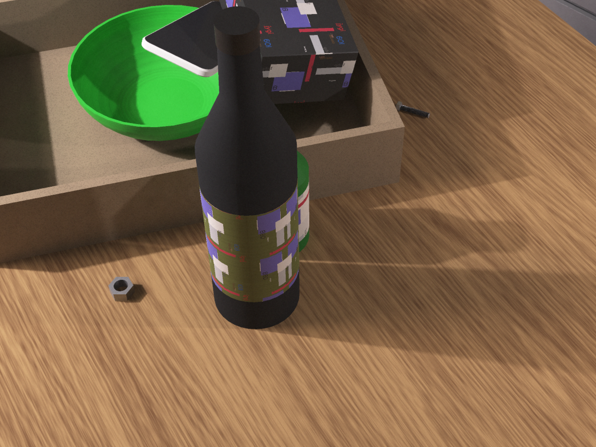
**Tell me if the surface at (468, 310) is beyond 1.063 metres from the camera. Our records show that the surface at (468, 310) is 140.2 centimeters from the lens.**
Yep

